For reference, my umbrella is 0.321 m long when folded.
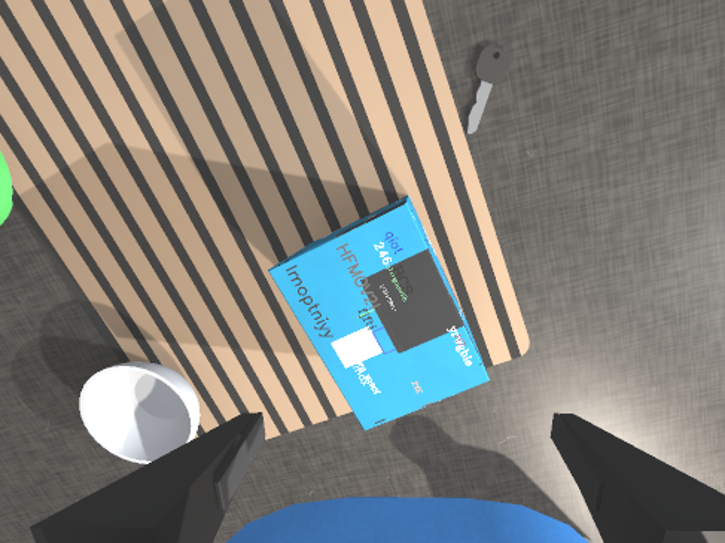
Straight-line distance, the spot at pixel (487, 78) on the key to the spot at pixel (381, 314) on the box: 0.164 m.
